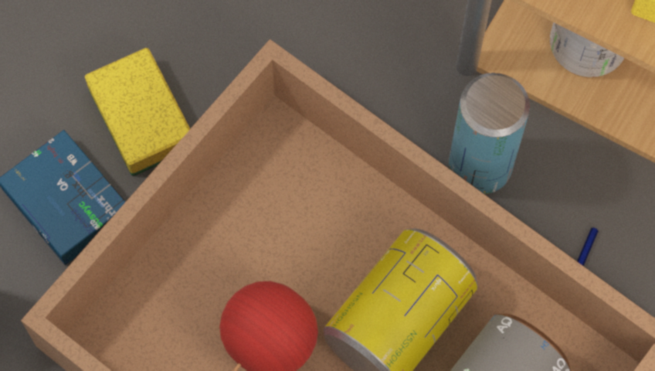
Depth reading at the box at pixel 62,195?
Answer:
About 140 centimeters
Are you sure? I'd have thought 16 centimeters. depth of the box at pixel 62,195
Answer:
About 140 centimeters
